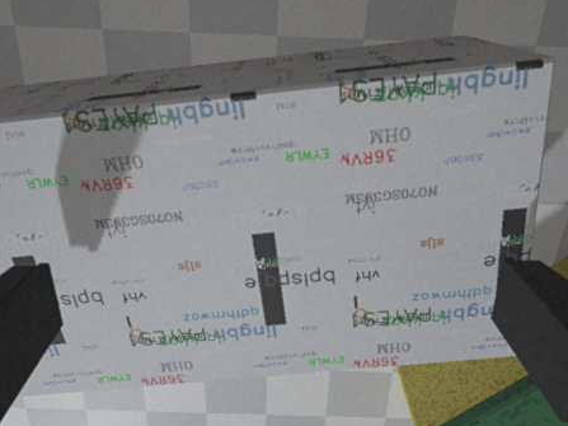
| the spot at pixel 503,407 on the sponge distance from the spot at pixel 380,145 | 10 cm |
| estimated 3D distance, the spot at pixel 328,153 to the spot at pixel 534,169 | 4.4 cm |
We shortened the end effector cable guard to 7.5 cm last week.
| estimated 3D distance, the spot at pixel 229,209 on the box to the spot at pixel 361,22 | 7.2 cm |
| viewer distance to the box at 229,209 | 10.3 cm |
